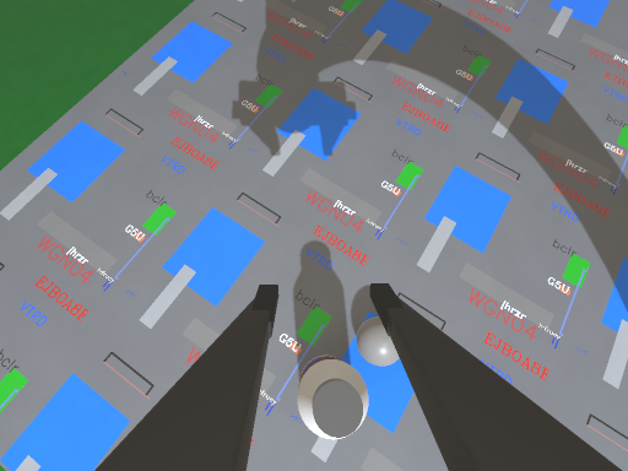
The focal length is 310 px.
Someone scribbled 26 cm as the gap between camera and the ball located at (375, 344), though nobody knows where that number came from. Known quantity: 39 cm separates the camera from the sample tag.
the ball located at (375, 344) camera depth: 26.6 cm
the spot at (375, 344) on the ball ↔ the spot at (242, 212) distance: 19.3 cm
